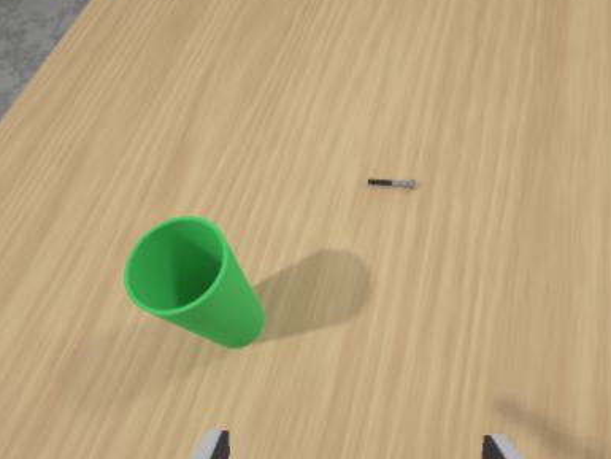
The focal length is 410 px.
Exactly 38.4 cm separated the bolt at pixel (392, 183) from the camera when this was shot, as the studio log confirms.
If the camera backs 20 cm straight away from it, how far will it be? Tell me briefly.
That would be 58.4 cm.
